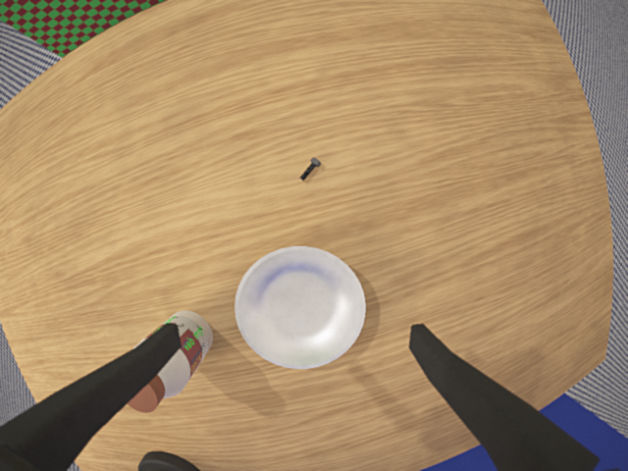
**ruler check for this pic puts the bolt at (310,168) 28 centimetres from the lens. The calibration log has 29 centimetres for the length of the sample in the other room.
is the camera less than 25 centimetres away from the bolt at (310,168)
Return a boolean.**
false

